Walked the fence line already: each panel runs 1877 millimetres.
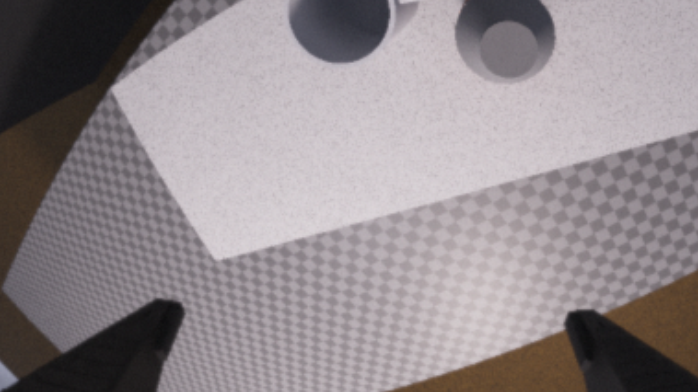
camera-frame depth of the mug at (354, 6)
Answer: 350 millimetres
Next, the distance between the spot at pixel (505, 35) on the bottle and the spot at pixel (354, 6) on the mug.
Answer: 173 millimetres
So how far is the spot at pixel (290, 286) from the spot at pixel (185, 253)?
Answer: 144 millimetres
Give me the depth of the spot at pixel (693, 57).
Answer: 289 millimetres
